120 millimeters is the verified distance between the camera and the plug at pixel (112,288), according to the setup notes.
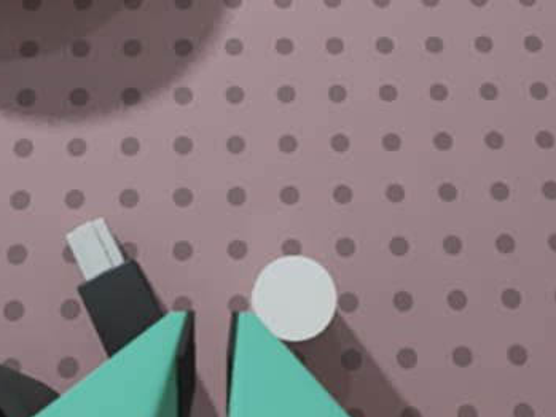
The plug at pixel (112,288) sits 120 millimeters from the camera.
